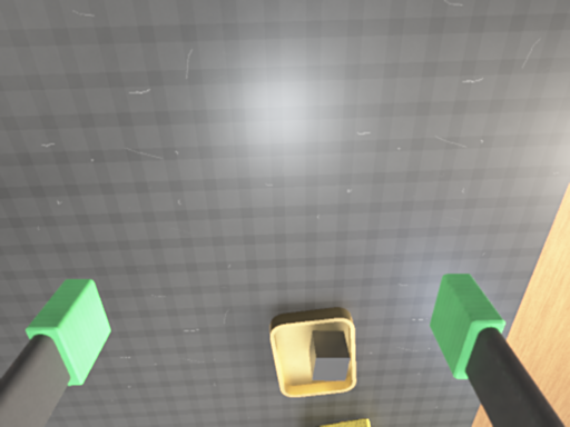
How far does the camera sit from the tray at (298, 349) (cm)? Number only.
31.5
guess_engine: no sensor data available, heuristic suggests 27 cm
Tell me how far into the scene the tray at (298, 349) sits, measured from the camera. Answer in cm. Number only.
31.5
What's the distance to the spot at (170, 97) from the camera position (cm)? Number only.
20.9
